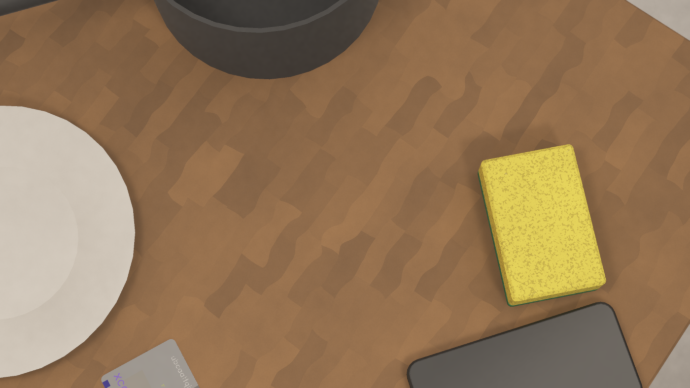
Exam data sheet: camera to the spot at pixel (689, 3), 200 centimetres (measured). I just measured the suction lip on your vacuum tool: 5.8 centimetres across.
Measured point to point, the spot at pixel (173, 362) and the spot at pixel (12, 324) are 12.3 centimetres apart.
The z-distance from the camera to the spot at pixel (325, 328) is 92.3 centimetres.
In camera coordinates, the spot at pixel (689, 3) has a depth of 200 centimetres.
